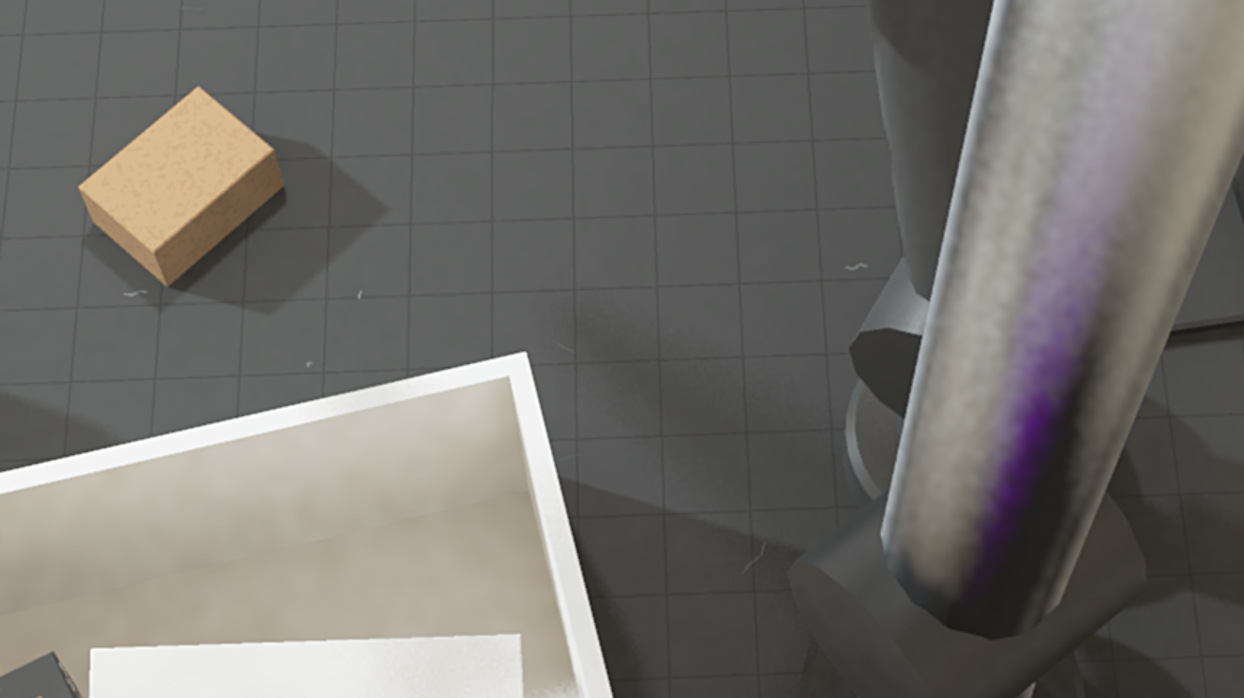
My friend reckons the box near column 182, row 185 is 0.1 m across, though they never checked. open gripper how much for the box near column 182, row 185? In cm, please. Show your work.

Distance ≈ 123.2 cm
Edge pixels: (116, 242), (247, 128)
Size in the image = √((247 − 116)² + (242 − 128)²) = 174 px
Focal length ≈ 2610 px
Actual size = distance × size in the image ÷ focal length = 123.2 × 174 ÷ 2610 = 8.2 cm
